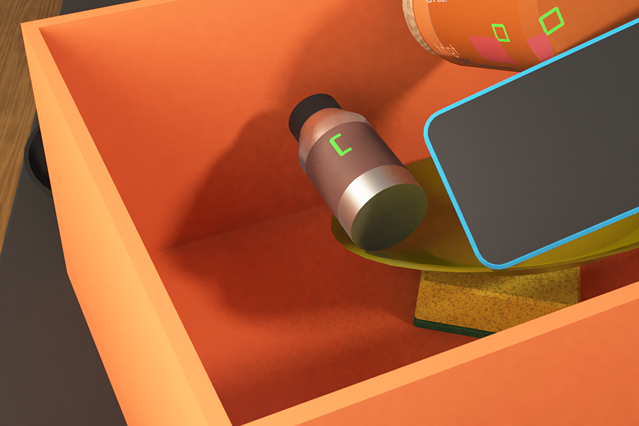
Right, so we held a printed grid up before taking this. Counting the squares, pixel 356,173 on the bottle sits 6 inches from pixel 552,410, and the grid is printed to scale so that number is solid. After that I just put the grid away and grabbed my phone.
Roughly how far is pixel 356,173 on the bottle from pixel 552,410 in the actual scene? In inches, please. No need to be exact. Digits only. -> 6
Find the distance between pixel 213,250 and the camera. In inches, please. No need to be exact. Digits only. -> 23
